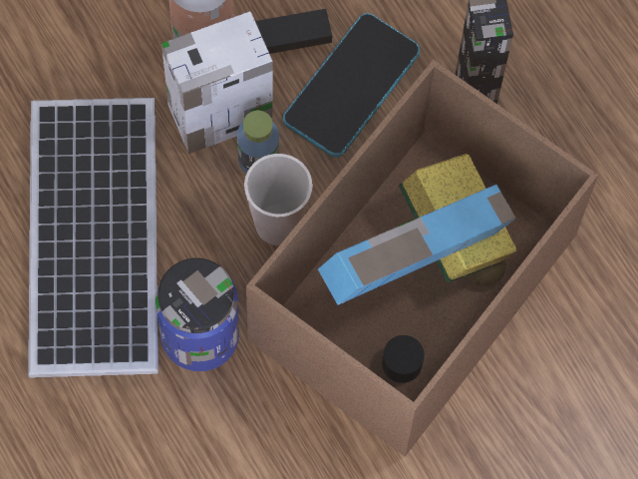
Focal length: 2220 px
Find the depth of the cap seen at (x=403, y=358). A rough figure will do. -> 2.2 m
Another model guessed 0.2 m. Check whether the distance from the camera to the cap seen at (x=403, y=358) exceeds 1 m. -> yes
